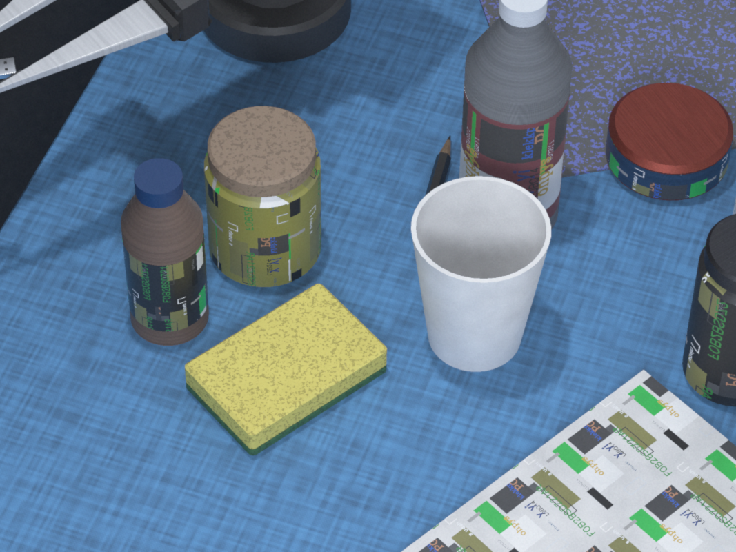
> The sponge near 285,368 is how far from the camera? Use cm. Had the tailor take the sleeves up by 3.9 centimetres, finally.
164 cm
